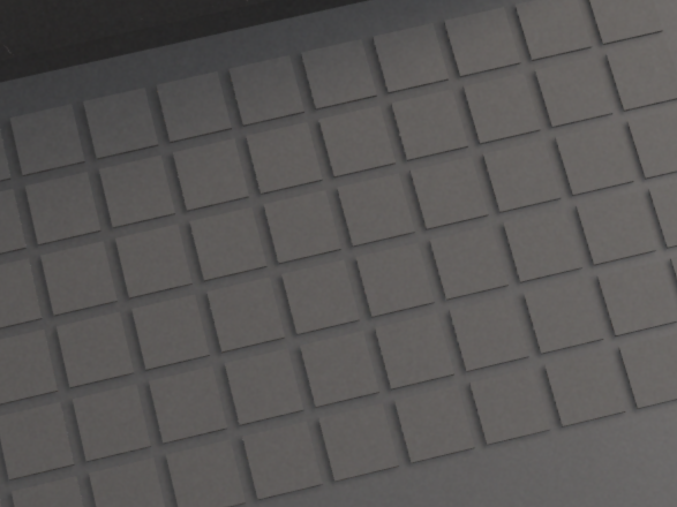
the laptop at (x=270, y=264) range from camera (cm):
57.5
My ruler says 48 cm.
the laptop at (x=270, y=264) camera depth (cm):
48
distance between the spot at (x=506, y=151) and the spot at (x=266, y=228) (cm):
5.3
